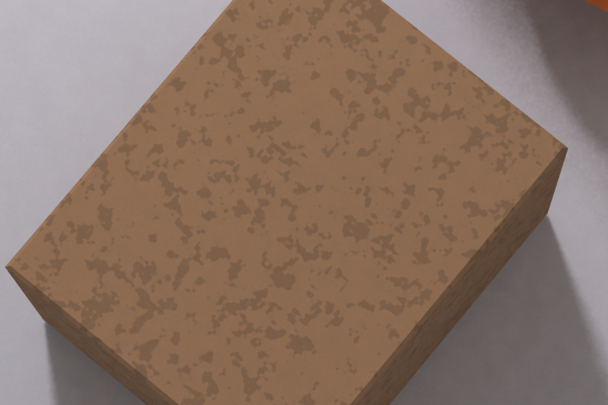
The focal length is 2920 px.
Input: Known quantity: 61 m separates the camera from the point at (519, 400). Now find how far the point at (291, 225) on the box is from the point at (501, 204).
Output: 4 cm
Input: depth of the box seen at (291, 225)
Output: 55.3 cm
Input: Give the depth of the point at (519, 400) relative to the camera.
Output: It looks closer to 61.4 cm, so I'd double-check that 61 m.
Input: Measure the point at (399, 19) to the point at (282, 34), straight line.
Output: 2.3 cm
